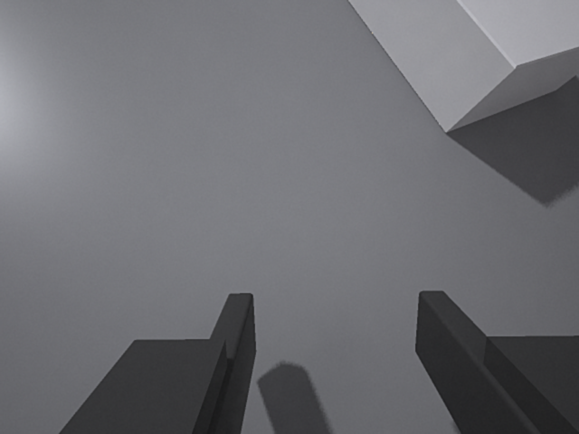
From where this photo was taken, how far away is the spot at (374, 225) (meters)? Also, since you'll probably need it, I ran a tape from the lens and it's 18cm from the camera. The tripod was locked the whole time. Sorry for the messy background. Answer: 0.18 meters
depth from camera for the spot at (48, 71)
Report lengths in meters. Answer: Around 0.167 meters
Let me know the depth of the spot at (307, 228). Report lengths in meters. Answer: Around 0.169 meters
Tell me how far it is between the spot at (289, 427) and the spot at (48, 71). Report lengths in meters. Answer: Around 0.198 meters
